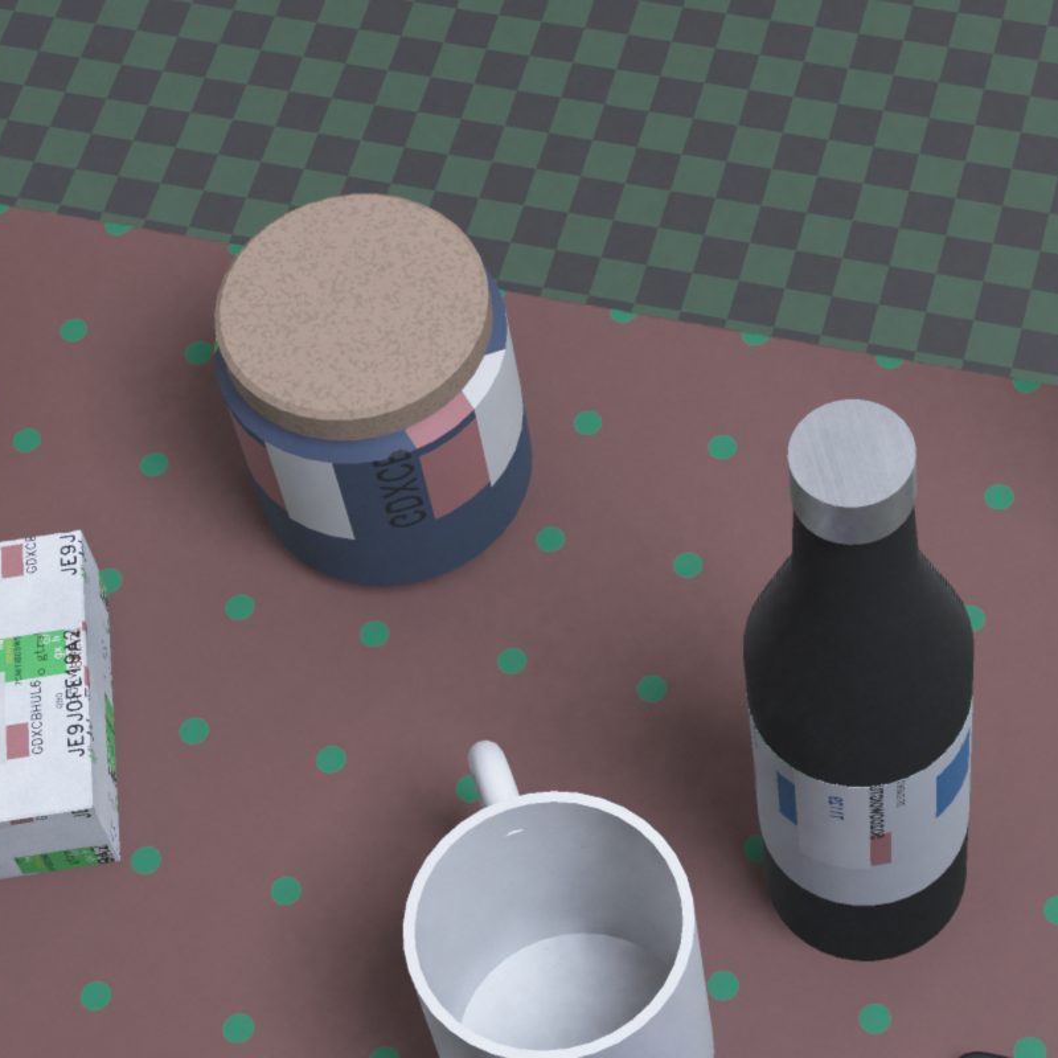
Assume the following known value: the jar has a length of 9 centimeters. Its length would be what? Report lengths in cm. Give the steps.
Physical span ~ 9.0 cm (as stated)
No estimate is needed, so the answer is 9.0 cm.
